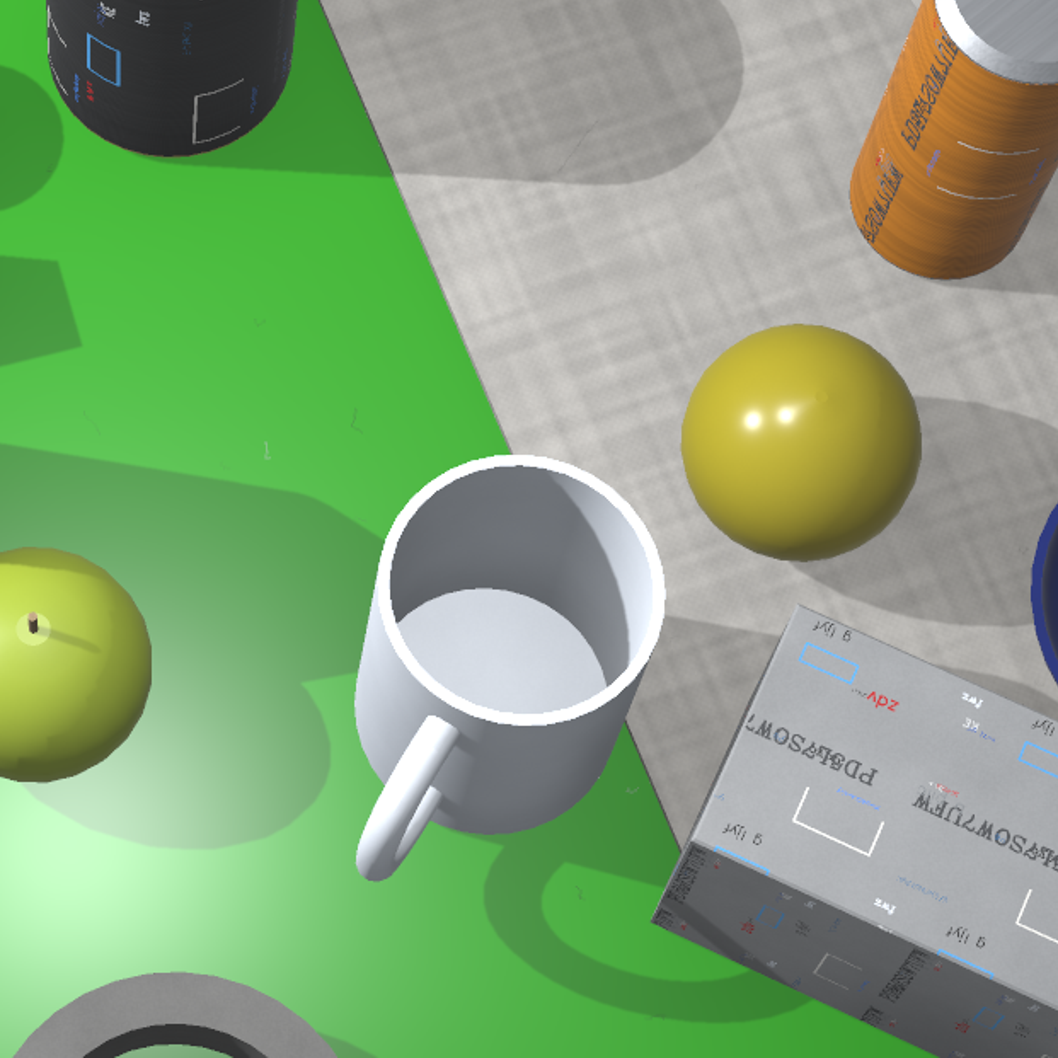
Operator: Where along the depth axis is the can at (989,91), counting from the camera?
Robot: Roughly 102.7 centimetres
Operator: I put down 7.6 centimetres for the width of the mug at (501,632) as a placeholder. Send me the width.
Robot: Roughly 7.2 centimetres
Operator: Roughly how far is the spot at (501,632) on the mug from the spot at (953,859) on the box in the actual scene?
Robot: Roughly 15.7 centimetres
